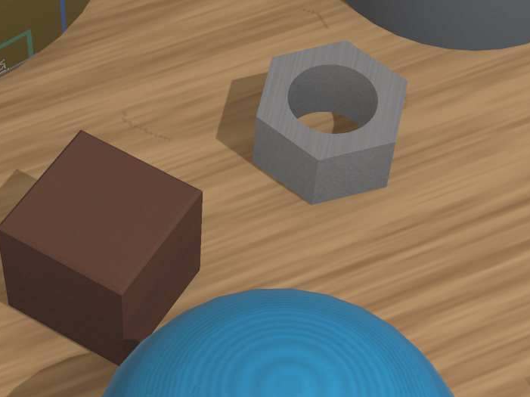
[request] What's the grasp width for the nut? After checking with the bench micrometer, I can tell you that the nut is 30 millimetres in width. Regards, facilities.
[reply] 30 millimetres
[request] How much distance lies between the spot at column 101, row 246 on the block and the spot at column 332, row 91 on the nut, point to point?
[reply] 79 millimetres
